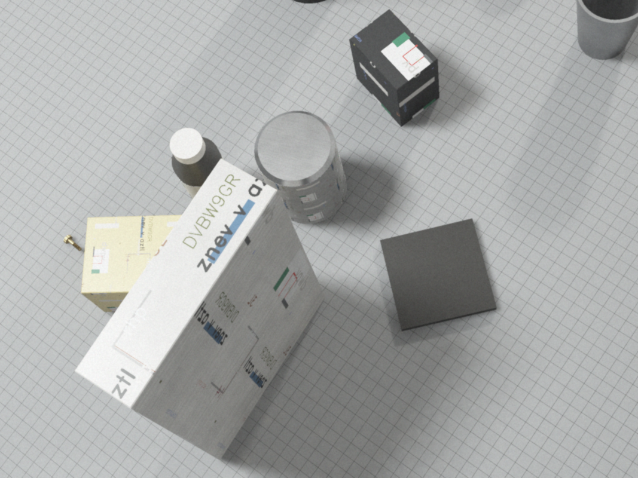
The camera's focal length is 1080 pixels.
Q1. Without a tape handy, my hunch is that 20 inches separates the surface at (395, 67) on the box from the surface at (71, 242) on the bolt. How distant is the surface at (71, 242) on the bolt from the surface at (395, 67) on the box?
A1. I get 14.4 inches.

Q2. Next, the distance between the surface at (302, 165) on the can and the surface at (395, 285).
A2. That's roughly 6 inches.

